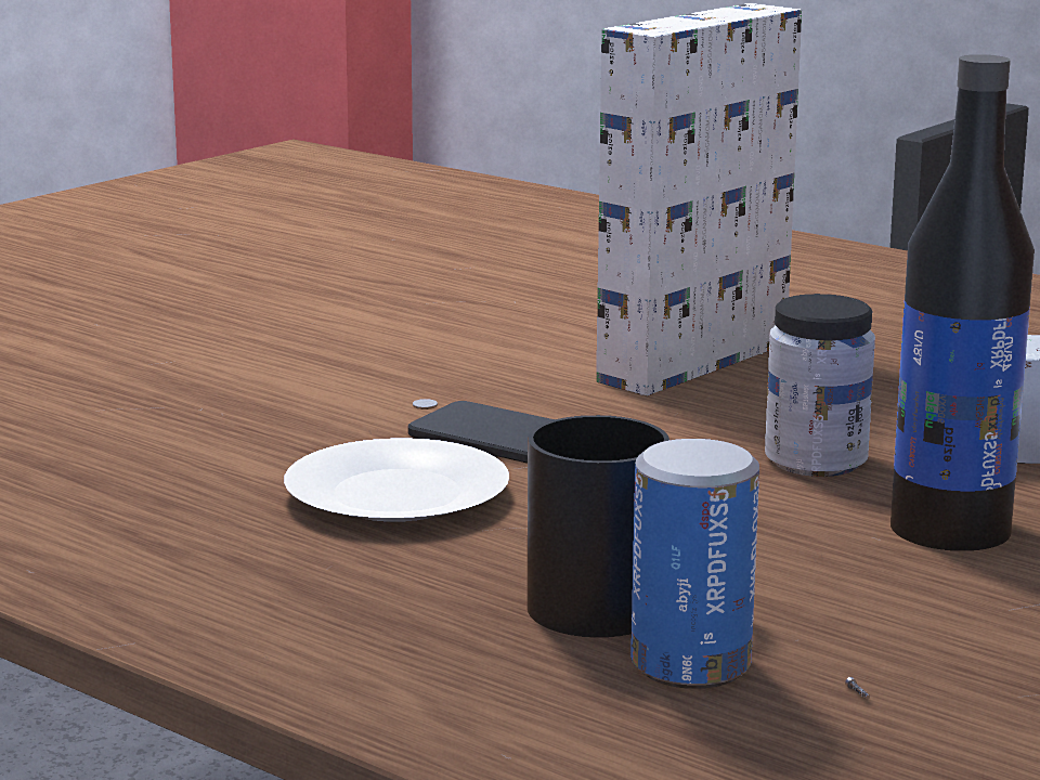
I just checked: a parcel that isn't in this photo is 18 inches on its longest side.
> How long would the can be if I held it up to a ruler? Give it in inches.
5.3 inches
